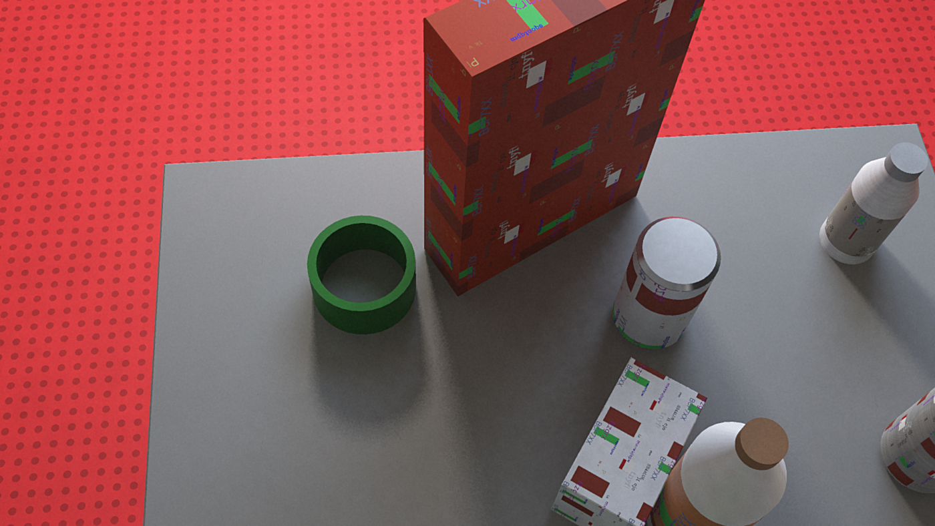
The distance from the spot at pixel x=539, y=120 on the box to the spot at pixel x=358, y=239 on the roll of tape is 24.6cm.
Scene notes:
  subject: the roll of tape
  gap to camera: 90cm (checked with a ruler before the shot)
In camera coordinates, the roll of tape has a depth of 90cm.
